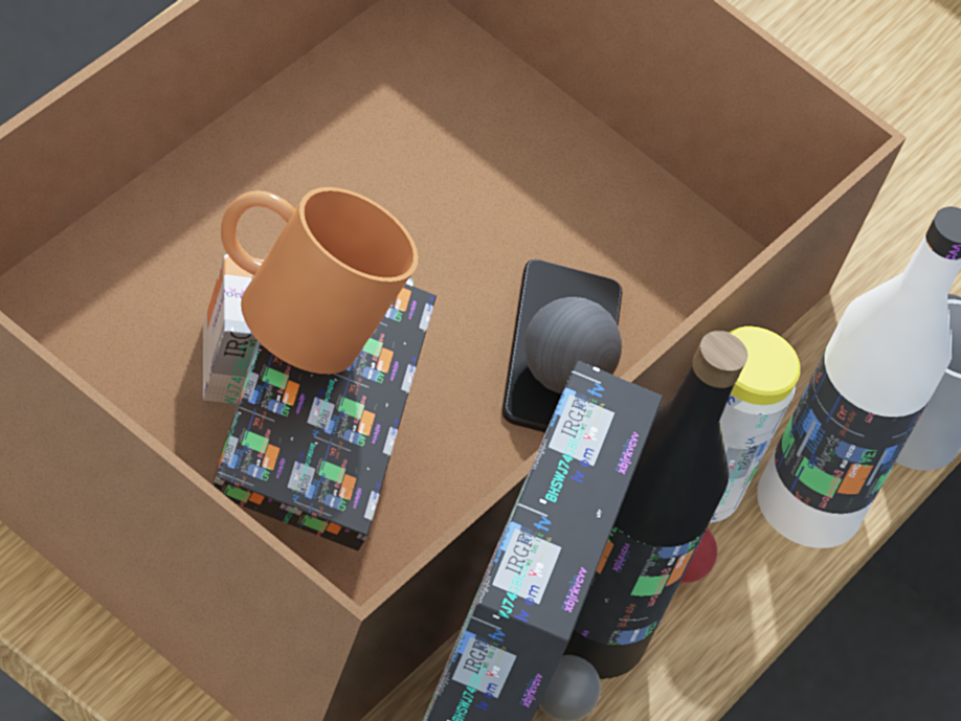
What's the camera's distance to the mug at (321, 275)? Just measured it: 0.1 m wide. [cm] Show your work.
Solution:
True size = 10.0 cm (your figure)
Opposite edges: (225, 212), (382, 317)
Size in the image = √((382 − 225)² + (317 − 212)²) = 189 px
Focal length ≈ 3830 px
Depth = focal length × true size ÷ size in the image = 3830 × 10.0 ÷ 189 = 202.6 cm
